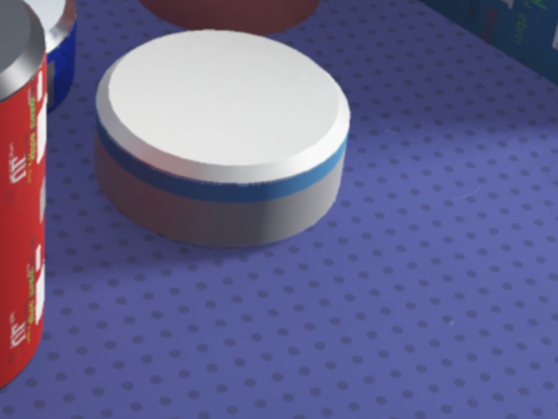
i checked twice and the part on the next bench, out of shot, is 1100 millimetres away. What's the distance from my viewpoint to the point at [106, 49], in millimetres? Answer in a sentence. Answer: Seen from the camera, the point at [106, 49] lies at a depth of 604 millimetres.
